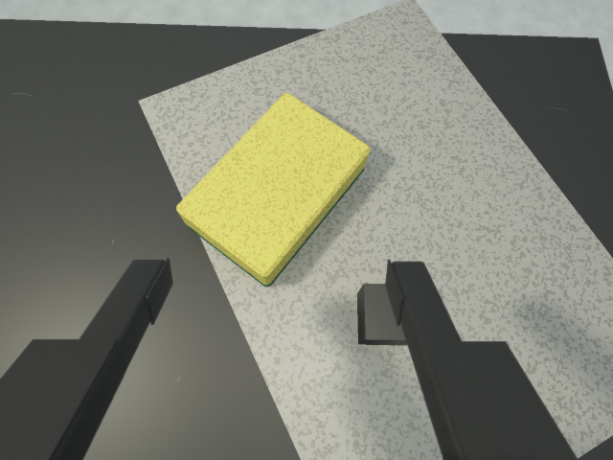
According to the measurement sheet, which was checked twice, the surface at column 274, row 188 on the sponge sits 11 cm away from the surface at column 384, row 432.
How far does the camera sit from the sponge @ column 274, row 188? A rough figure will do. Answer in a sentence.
The depth is 19 cm.
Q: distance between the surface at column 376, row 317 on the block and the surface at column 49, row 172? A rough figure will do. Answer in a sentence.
It comes to 17 cm.
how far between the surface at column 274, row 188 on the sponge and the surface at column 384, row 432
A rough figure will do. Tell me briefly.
According to the information above, 11 cm.
